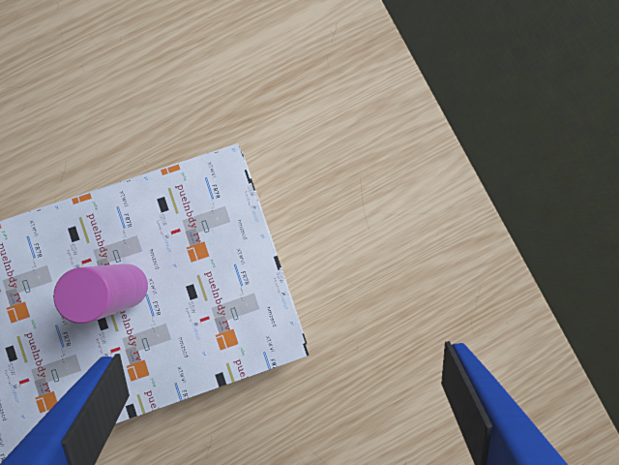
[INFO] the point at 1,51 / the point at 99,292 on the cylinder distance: 0.209 m.
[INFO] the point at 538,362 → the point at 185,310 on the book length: 0.241 m.
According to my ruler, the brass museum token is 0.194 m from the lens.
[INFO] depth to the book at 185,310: 0.274 m.
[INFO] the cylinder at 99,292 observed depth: 0.216 m.
